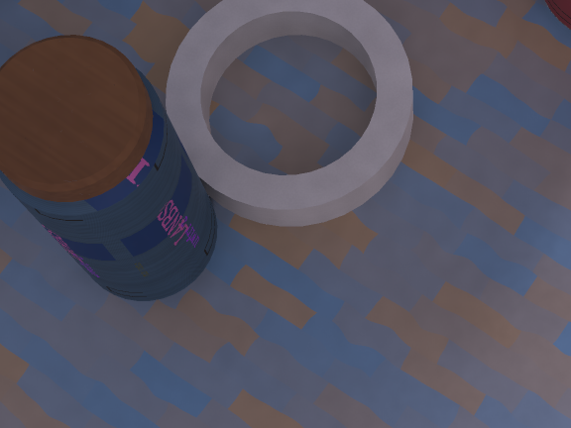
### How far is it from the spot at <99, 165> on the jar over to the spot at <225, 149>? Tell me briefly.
Approximately 160 mm.

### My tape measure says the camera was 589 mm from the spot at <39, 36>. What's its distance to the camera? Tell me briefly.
589 mm from the camera.

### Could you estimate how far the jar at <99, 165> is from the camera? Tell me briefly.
Depth: 416 mm.

